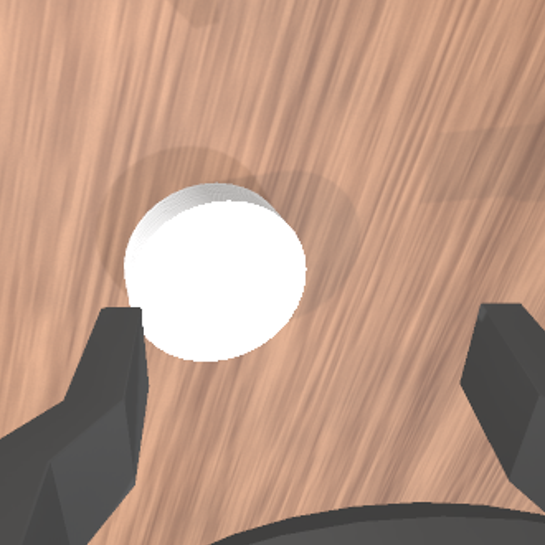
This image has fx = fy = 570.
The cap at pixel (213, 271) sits 18cm from the camera.
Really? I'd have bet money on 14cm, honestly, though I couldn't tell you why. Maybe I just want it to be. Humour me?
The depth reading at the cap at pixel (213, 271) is 18cm.
